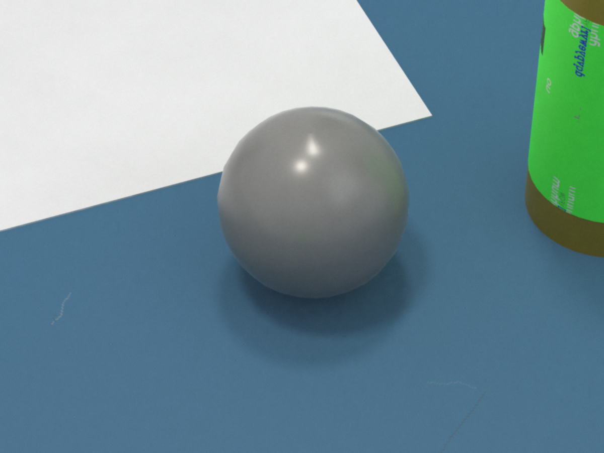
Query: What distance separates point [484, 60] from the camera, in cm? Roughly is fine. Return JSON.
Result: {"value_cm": 49}
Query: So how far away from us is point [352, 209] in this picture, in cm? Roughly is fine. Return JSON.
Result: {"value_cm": 38}
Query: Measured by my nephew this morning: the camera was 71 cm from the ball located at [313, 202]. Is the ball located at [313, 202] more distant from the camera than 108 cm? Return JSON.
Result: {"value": false}
